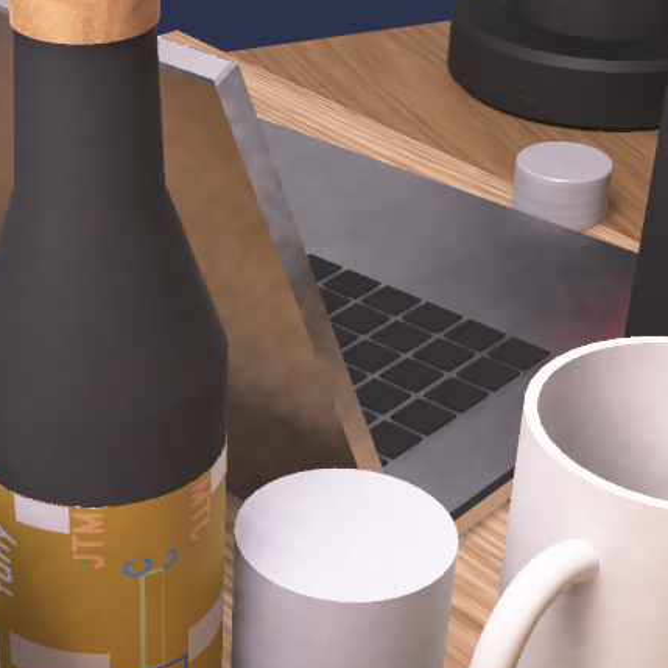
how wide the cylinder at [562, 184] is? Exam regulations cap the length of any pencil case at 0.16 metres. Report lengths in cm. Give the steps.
Depth ≈ 72.0 cm
Edge pixels: (513, 177), (607, 192)
Size in the image = √((607 - 513)² + (192 - 177)²) = 95 px
Focal length ≈ 1720 px
Real size = depth × size in the image / focal length = 72.0 × 95 / 1720 = 4.0 cm
